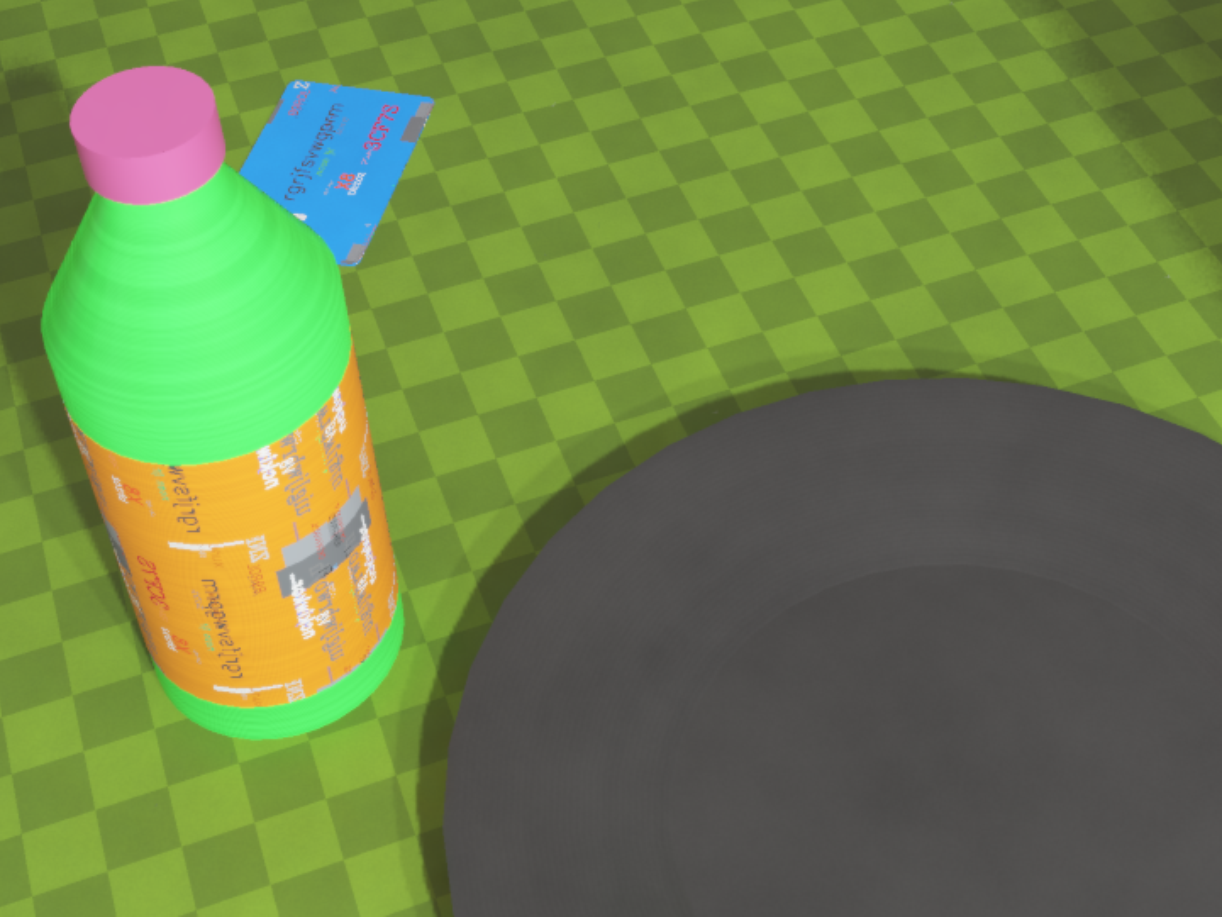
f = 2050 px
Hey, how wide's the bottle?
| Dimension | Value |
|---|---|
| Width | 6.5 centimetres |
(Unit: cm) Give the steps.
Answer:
Real size ≈ 6.5 cm (as stated)
No estimate is needed, so the answer is 6.5 cm.
